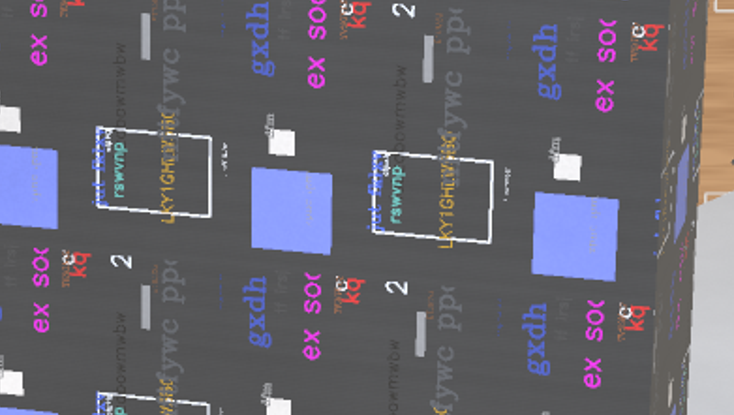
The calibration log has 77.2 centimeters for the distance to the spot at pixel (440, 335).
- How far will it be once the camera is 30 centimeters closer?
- 47.2 centimeters
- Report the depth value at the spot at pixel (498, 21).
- 74.8 centimeters
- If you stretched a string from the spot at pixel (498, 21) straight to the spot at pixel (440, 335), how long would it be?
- 7.1 centimeters
